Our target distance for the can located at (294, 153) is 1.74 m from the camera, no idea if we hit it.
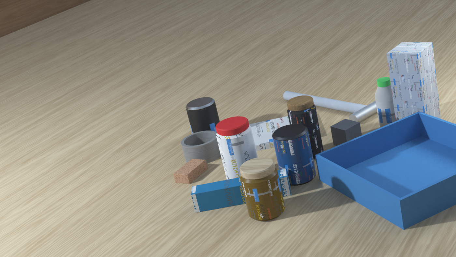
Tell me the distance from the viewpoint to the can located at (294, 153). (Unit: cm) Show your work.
True size ~ 7.2 cm
Opposite edges: (276, 158), (311, 151)
Apparent size = sqrt((311 - 276)**2 + (158 - 151)**2) = 36 px
Focal length ~ 680 px
Depth = focal length * true size / apparent size = 680 * 7.2 / 36 = 136.0 cm
